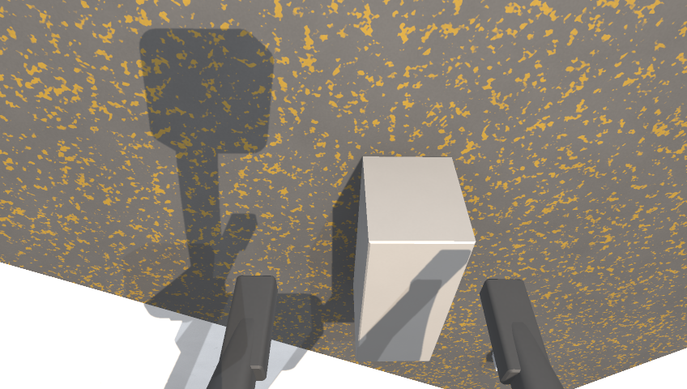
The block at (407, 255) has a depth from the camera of 6 in.
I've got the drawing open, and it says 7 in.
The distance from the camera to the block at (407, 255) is 7 in.
